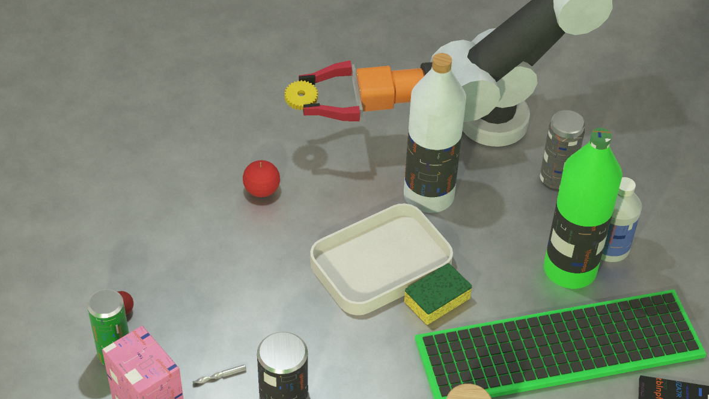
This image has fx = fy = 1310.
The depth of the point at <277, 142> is 2.3 m.
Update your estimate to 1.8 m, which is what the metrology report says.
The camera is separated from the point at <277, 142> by 1.8 m.
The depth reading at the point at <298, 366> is 1.5 m.
